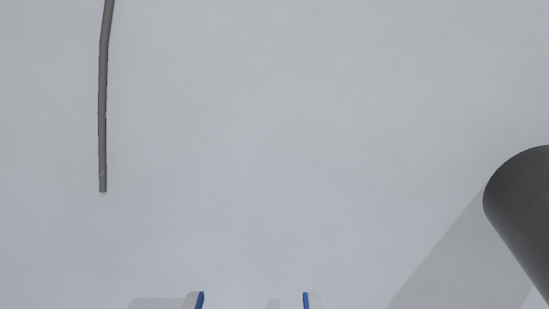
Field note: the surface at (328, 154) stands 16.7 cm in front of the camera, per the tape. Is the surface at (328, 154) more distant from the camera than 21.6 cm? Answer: no
